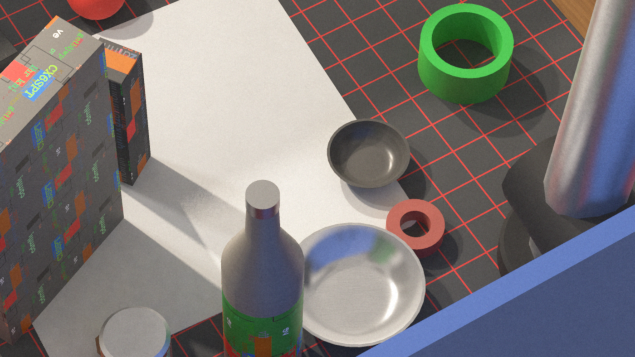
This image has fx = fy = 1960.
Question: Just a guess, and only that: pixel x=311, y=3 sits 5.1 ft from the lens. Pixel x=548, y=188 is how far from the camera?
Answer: 6.1 ft

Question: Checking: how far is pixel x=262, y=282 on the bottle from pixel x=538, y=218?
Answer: 1 ft

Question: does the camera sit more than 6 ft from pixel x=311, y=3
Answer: yes

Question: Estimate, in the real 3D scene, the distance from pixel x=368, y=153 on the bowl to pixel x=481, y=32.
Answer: 0.6 ft

